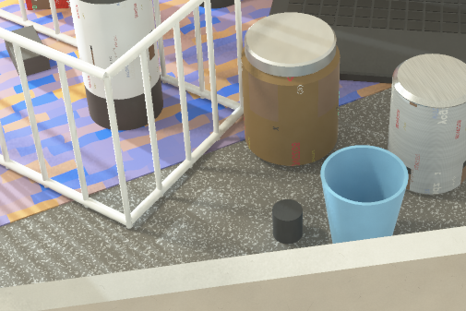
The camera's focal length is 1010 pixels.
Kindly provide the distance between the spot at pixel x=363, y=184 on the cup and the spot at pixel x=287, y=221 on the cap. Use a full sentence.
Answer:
Measured in 3D, the distance from the spot at pixel x=363, y=184 on the cup to the spot at pixel x=287, y=221 on the cap is 74 mm.
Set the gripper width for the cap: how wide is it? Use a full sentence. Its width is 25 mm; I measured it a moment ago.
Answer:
The width of the cap is 25 mm.
